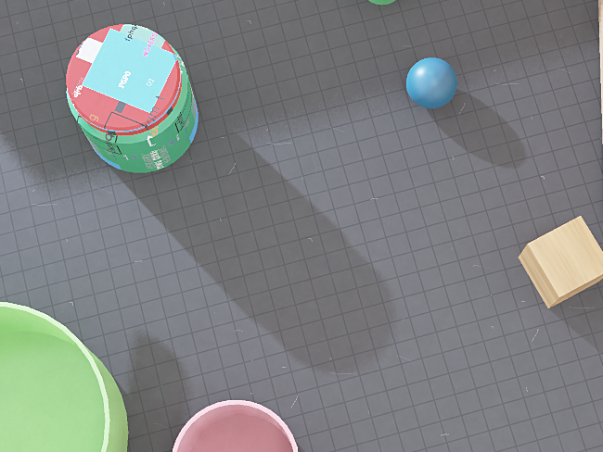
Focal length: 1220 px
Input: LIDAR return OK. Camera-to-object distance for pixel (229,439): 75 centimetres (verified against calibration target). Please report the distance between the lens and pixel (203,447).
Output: Approximately 74.9 centimetres.
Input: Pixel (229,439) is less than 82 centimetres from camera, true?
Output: Yep.
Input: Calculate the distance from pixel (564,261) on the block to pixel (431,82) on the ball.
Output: Approximately 14.2 centimetres.
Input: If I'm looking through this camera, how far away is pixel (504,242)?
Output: Approximately 78.1 centimetres.
